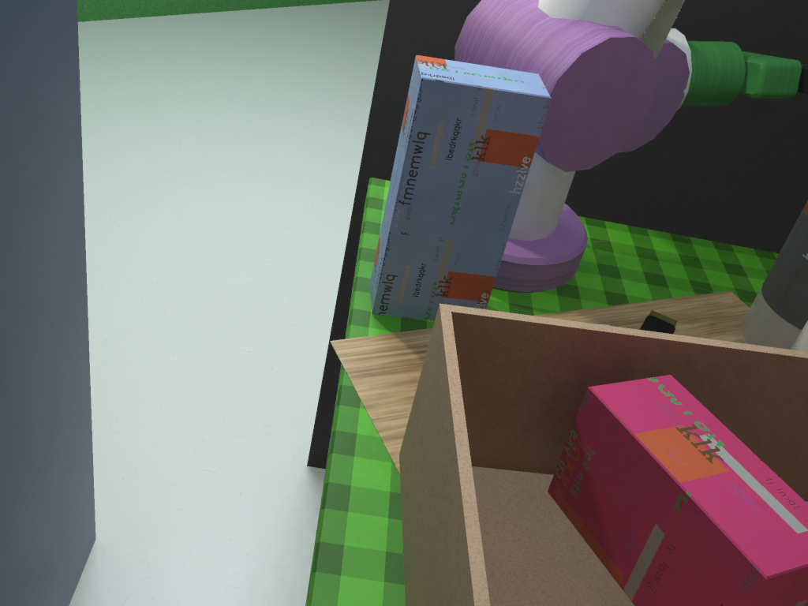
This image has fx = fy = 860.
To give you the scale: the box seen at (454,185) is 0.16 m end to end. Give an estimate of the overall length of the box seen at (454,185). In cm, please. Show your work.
Real size = 16.0 cm (given)
So the length is 16.0 cm.
